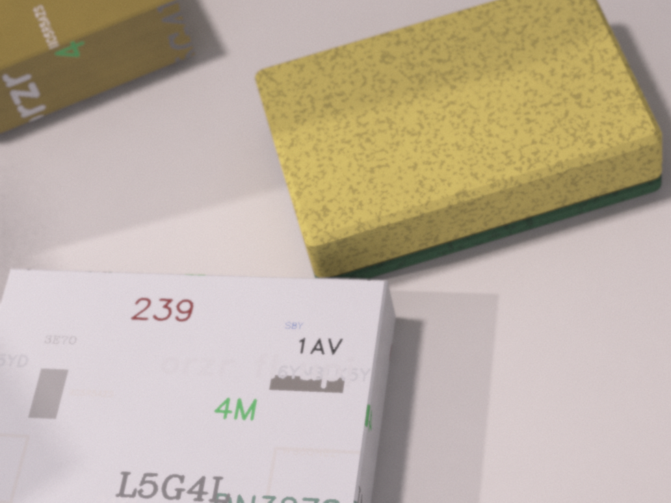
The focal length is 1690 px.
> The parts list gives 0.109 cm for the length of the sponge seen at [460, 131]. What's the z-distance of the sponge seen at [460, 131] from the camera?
0.504m.
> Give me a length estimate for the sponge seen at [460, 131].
It looks closer to 0.109m, so I'd double-check that 0.109 cm.
